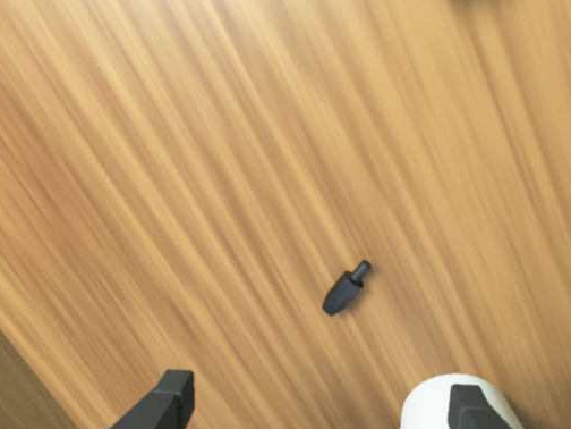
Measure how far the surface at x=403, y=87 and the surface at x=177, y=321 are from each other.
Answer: 16.6 cm
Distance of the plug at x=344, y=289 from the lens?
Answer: 23.2 cm
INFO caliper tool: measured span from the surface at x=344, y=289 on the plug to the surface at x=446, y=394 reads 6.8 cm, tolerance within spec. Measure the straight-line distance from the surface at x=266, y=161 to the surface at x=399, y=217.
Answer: 6.1 cm
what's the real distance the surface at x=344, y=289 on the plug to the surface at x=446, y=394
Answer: 6.8 cm
